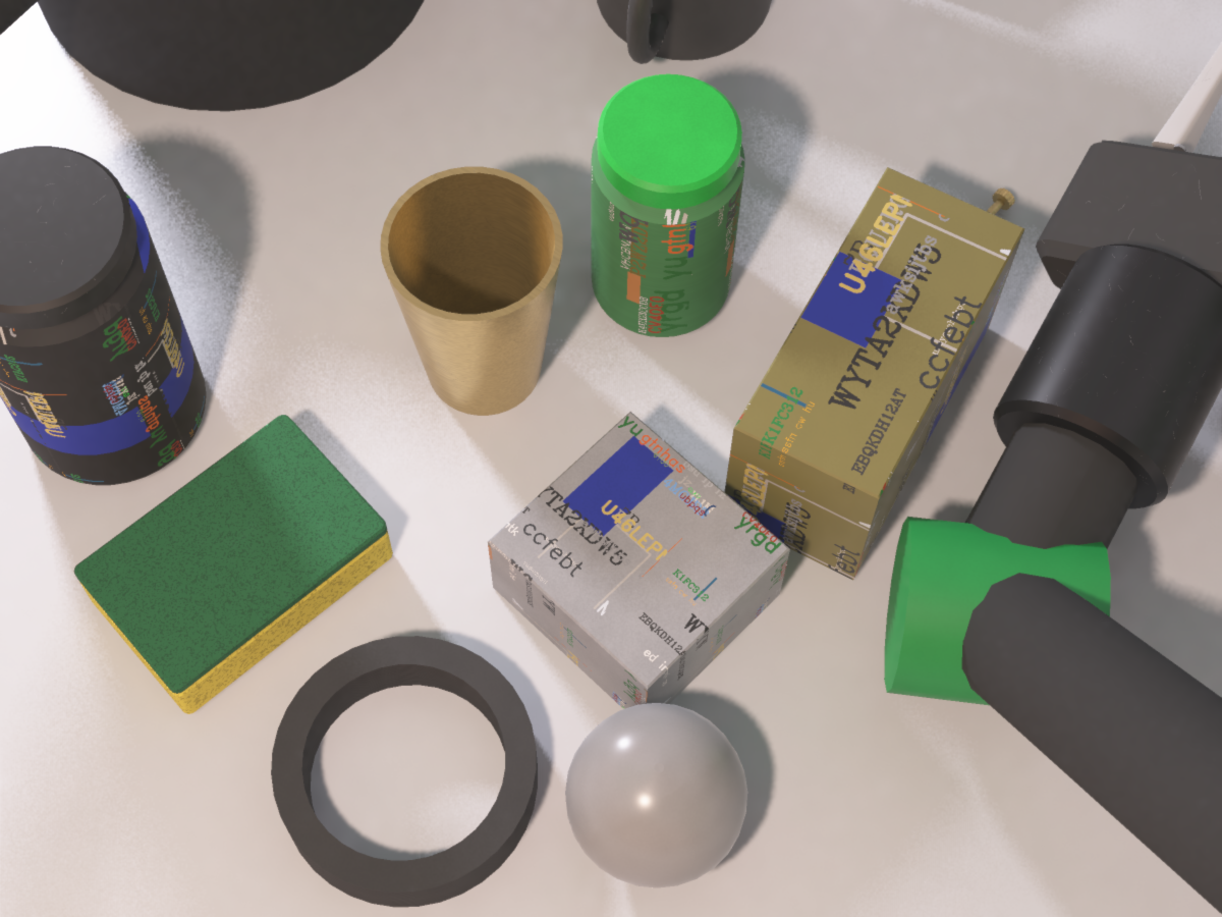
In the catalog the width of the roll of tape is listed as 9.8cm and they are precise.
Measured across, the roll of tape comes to 9.8cm.
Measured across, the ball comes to 6.5cm.
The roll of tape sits 74cm from the camera.
